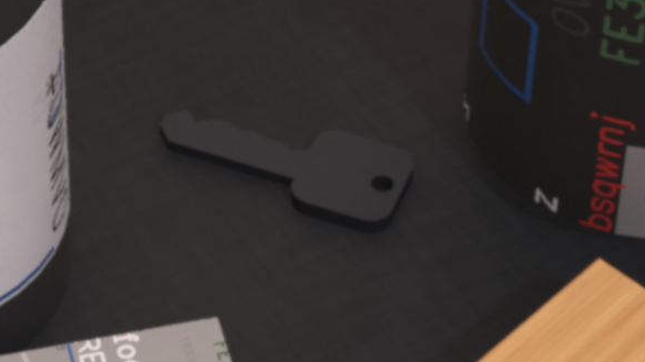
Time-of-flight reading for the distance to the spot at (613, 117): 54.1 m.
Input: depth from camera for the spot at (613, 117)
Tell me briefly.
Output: Roughly 54.1 cm. The 54.1 m figure must have the wrong number or unit.
